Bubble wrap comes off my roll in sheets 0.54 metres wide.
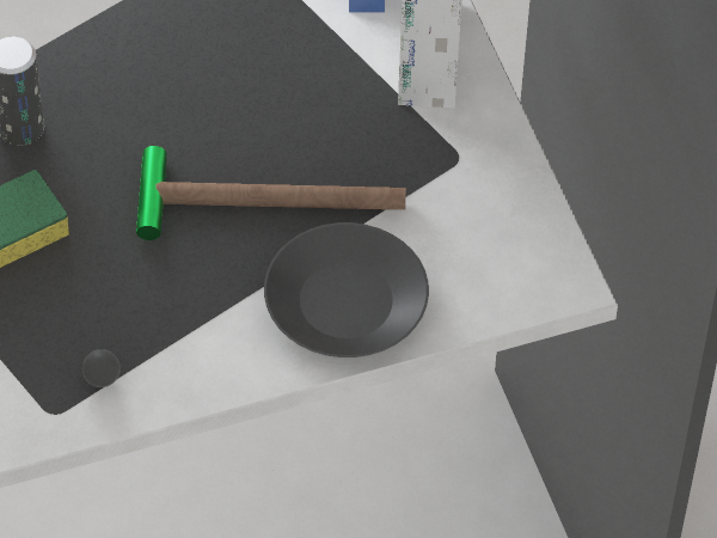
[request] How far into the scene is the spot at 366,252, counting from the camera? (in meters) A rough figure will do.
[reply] 3.1 metres
